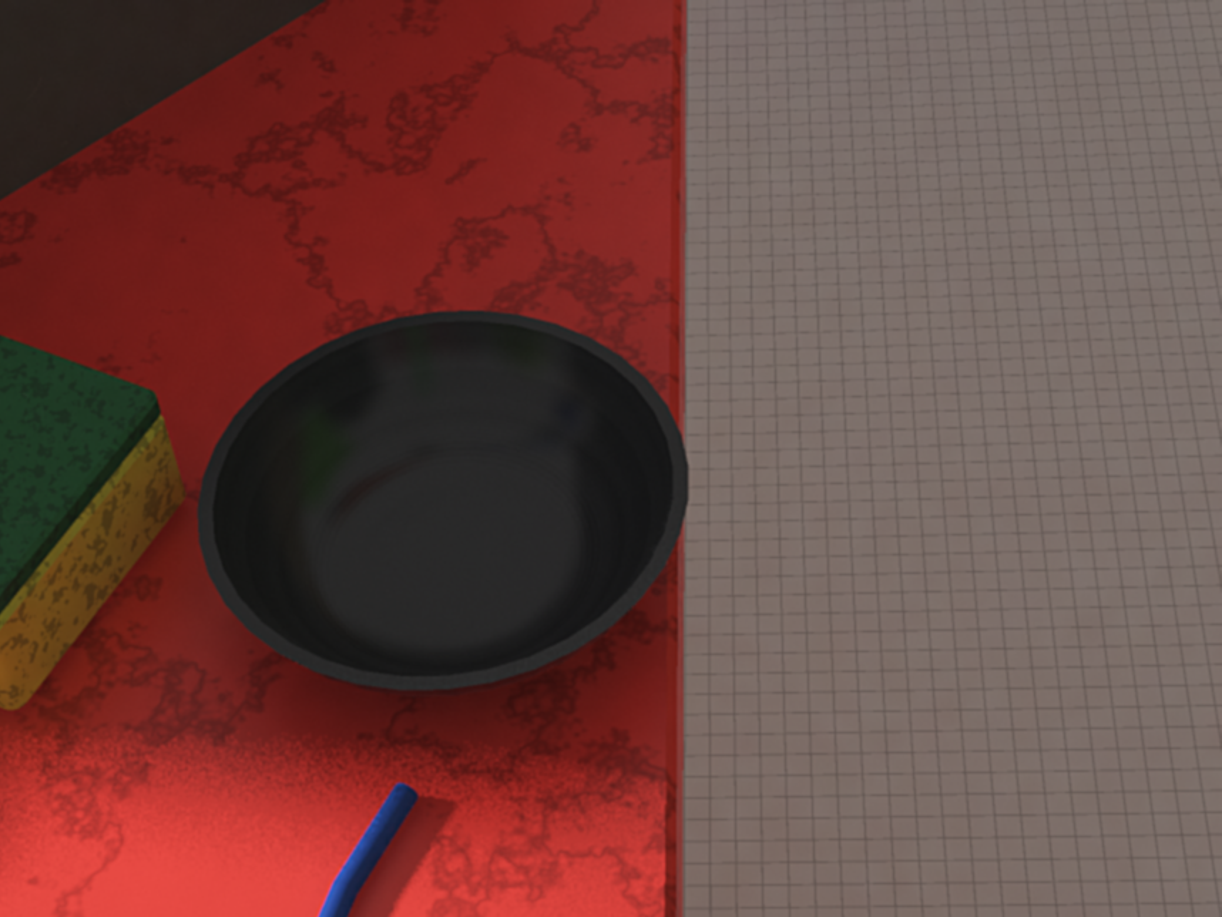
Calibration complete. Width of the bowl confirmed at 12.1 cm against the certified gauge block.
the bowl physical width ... 12.1 cm
